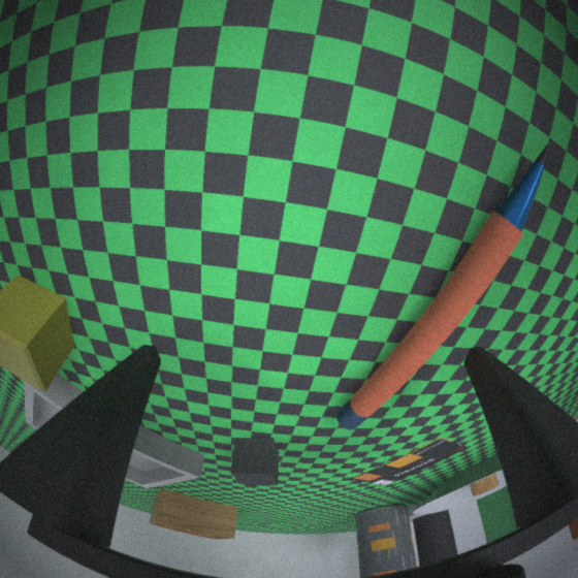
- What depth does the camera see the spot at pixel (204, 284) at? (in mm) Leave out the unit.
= 86
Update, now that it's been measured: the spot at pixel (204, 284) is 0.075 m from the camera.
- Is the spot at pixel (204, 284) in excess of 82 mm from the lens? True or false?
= false
